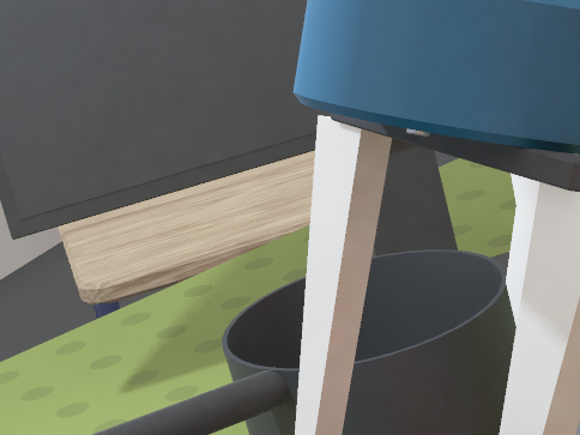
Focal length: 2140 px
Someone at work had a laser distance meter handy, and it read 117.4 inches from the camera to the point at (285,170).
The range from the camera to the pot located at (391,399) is 46 inches.
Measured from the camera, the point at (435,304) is 51.8 inches away.
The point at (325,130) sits 20.9 inches from the camera.
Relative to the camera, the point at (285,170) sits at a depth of 117.4 inches.
